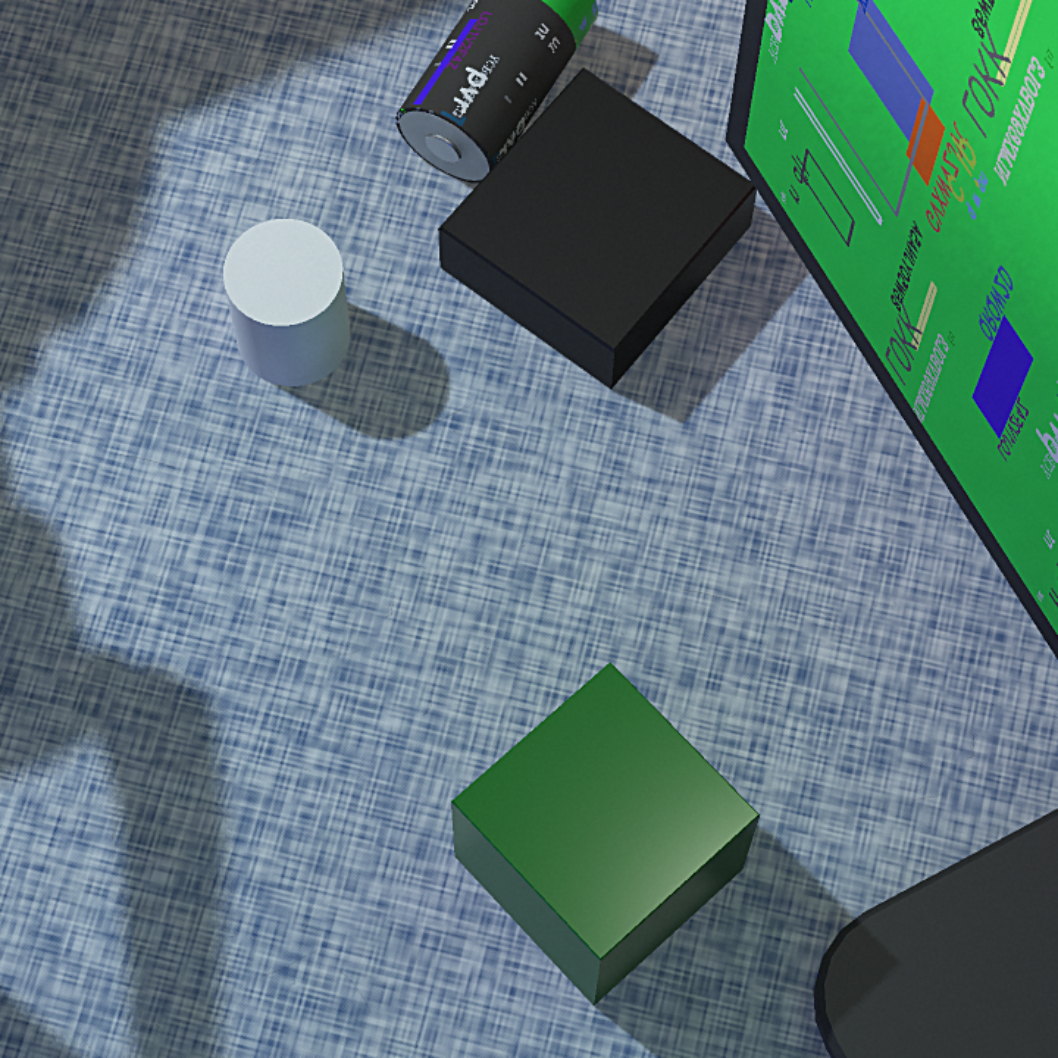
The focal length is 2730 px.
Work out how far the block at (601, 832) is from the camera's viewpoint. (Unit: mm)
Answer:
667
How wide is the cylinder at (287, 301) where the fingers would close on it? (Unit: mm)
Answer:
32
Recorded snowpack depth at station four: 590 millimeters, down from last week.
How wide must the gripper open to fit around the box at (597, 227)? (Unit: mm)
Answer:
65
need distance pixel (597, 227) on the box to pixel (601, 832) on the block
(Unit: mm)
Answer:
183
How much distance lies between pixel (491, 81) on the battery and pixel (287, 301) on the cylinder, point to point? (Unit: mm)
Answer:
91
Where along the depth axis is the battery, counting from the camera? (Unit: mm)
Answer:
770
